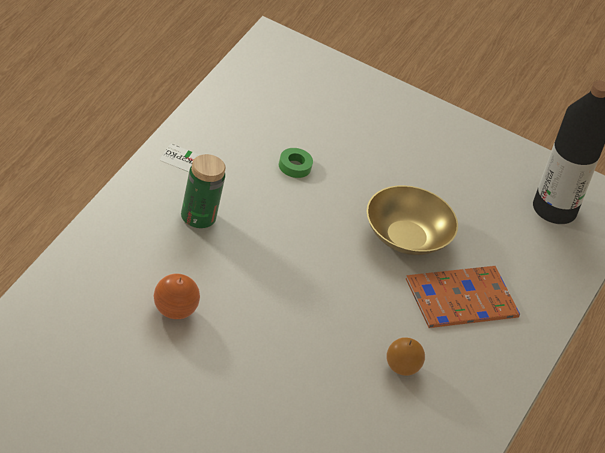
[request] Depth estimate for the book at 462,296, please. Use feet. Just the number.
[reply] 12
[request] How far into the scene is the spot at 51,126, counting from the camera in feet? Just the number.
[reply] 16.8
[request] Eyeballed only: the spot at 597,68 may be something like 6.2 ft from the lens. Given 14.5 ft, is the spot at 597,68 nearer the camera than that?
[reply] no
